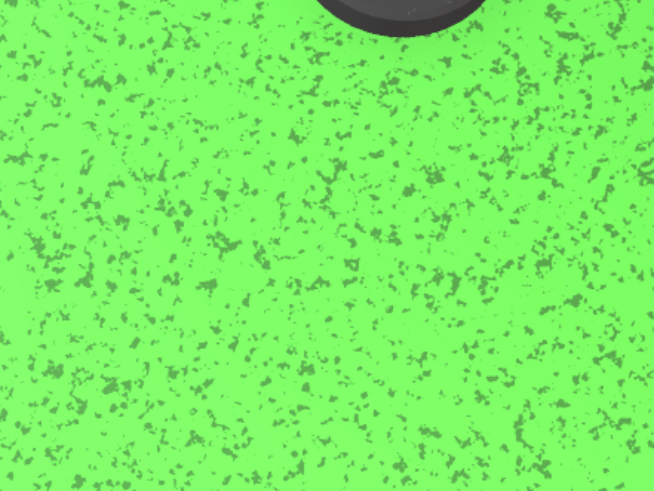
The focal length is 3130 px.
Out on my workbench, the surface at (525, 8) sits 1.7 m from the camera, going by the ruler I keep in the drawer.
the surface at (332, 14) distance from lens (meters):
1.7
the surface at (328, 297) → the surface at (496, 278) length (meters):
0.1
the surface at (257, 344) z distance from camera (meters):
1.6
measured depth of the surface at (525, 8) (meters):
1.7
